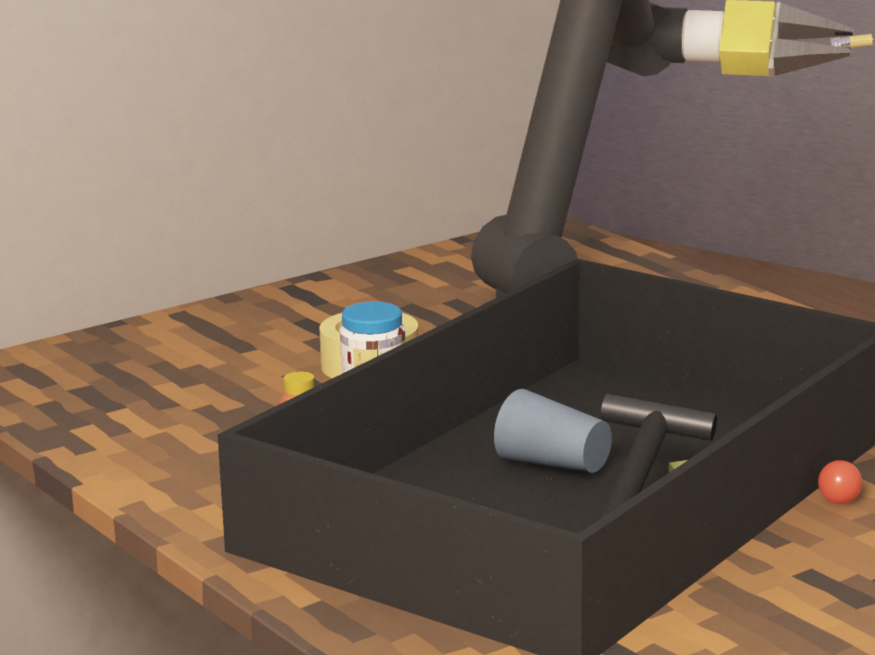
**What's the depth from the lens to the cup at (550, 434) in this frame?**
2.15 m

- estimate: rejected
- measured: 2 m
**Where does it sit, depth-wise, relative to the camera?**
2 m

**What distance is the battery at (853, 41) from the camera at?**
2.45 m

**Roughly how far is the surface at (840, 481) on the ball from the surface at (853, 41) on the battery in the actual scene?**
0.68 m

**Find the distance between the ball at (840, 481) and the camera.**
1.96 m

